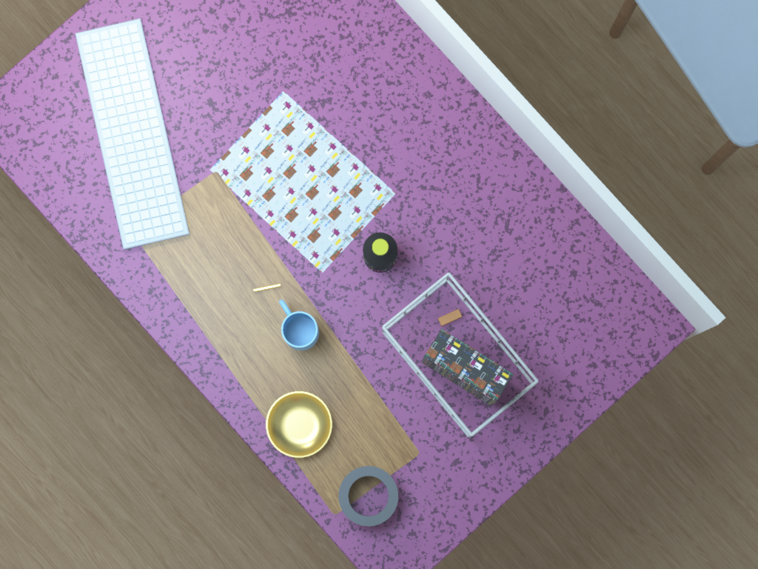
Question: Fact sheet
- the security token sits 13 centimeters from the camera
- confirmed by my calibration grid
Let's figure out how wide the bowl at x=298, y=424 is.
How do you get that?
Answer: Distance ≈ 399.1 cm
Endpoints: (266, 424), (331, 424)
Size in pixels = 331 - 266 = 65 px
Focal length ≈ 2090 px
Actual size = distance · size in pixels / focal length = 399.1 · 65 / 2090 = 12.4 cm
